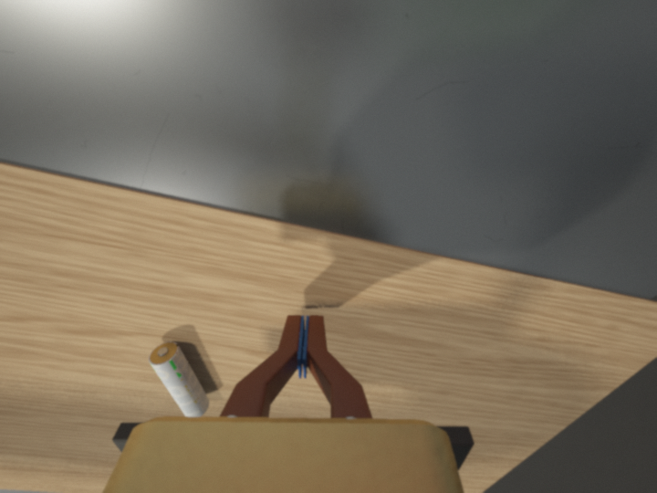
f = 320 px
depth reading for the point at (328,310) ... 6.2 inches
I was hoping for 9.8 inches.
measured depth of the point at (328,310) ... 6.2 inches
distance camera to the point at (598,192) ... 5 inches
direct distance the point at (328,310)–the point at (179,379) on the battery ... 3.3 inches
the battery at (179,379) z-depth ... 6.4 inches
